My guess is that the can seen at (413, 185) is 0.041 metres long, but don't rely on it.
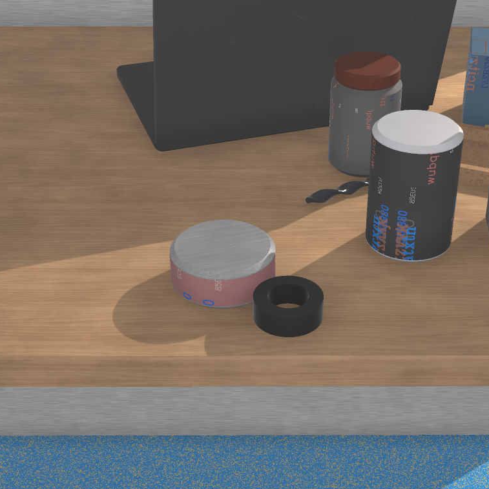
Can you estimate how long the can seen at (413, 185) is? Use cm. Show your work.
Depth ≈ 82.3 cm
Edges: (403, 261), (420, 111)
Size in the image = √((420 − 403)² + (261 − 111)²) = 151 px
Focal length ≈ 990 px
Actual size = depth × size in the image ÷ focal length = 82.3 × 151 ÷ 990 = 12.6 cm
